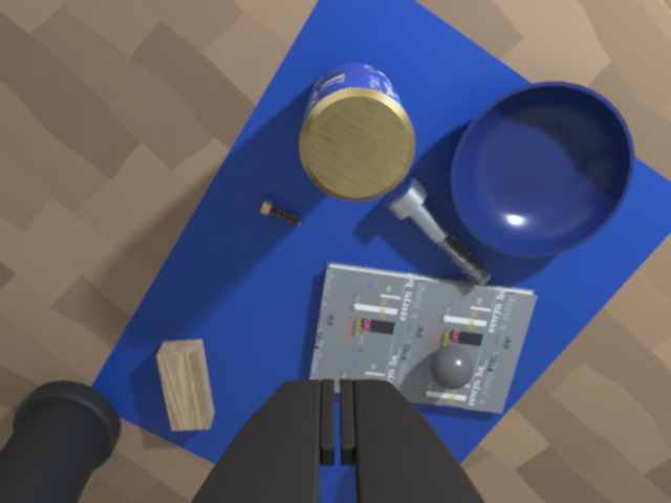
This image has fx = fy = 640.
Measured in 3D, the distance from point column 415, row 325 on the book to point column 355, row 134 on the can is 8.7 inches.
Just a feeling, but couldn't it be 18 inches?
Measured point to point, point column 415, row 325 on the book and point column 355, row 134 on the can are 8.7 inches apart.
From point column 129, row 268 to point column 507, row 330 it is 12.4 inches.
